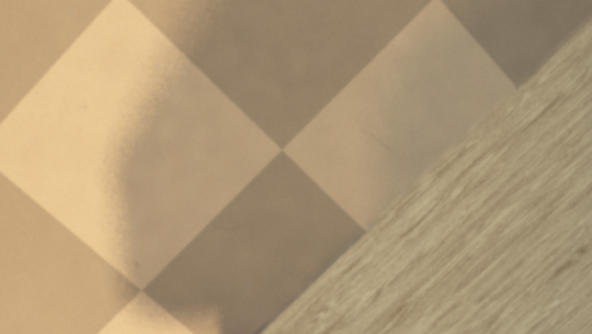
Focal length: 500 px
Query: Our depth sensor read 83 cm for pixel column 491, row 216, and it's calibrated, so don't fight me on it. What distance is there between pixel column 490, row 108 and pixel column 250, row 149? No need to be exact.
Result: It comes to 5 cm.
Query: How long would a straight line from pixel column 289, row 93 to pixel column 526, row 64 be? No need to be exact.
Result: 5 cm
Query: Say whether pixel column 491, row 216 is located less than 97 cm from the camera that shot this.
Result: yes
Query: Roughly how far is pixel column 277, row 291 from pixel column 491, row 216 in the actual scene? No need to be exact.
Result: It comes to 80 cm.
